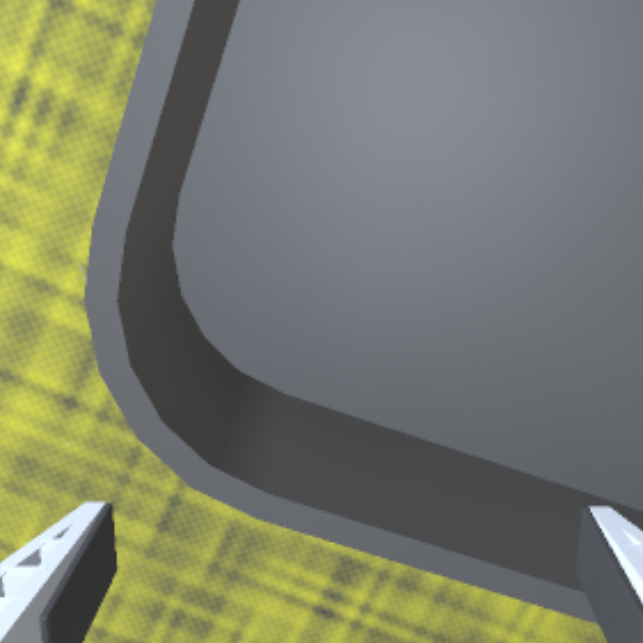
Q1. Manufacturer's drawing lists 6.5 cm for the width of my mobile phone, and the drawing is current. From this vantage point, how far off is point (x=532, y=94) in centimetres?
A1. 18.2

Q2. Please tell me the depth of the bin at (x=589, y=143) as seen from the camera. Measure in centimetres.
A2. 18.5

